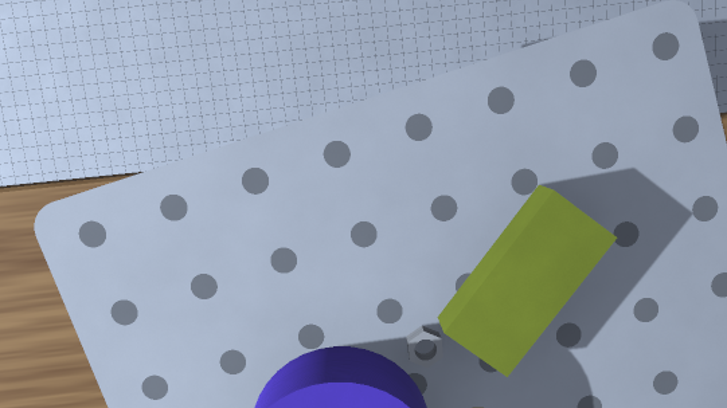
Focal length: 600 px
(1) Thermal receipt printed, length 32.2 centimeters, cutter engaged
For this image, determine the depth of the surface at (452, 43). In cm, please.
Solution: 92 centimeters
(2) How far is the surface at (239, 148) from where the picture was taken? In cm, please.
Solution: 33.4 centimeters
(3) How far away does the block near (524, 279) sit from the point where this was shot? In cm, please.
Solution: 32 centimeters
